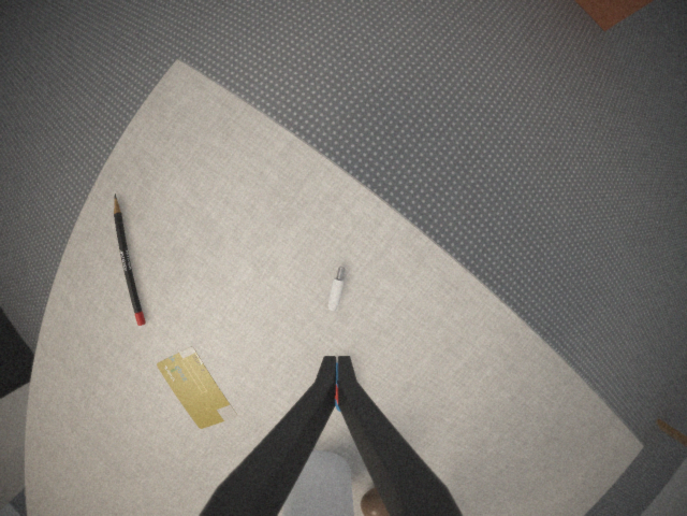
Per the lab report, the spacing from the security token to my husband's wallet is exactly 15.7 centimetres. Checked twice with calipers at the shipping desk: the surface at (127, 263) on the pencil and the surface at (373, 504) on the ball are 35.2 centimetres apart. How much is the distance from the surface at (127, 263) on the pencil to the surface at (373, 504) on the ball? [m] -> 0.352 m
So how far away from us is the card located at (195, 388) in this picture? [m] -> 0.276 m
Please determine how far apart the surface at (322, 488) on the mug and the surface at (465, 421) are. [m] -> 0.165 m
